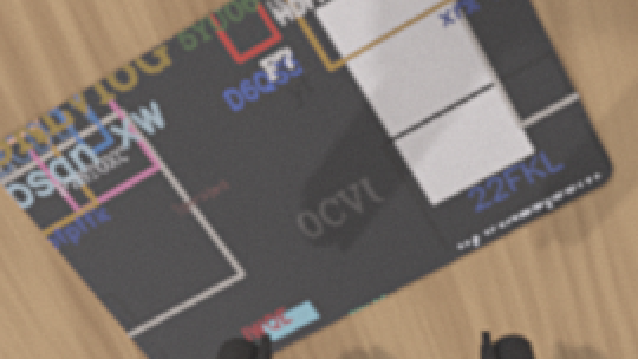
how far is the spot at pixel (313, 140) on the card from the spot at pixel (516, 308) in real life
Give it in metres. roughly 0.046 m
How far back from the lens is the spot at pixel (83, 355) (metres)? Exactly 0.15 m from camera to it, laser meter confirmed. 0.15 m
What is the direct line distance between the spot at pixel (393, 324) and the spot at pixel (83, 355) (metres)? roughly 0.054 m
